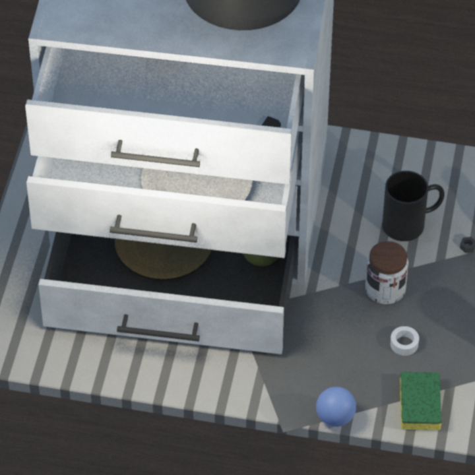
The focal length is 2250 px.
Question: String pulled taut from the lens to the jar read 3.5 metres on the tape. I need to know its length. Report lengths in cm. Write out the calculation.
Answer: Distance from the camera ~ 350.0 cm (your figure)
Edge pixels: (384, 303), (389, 241)
Apparent span = sqrt((389 - 384)**2 + (303 - 241)**2) = 62 px
True span = distance from the camera * apparent span / focal length = 350.0 * 62 / 2250 = 9.6 cm
